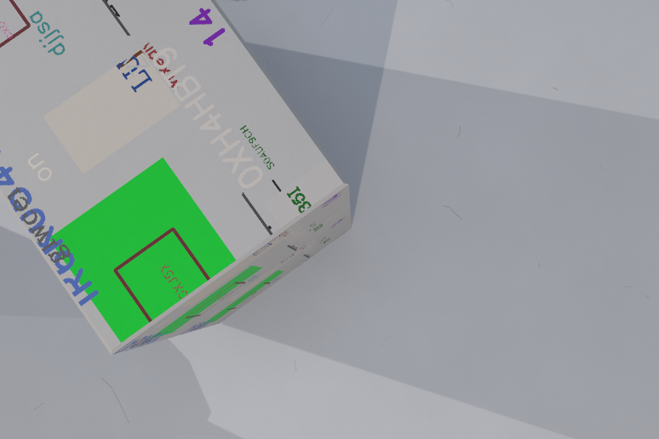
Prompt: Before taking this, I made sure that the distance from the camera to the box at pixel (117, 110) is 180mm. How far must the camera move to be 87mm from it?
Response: 93mm.

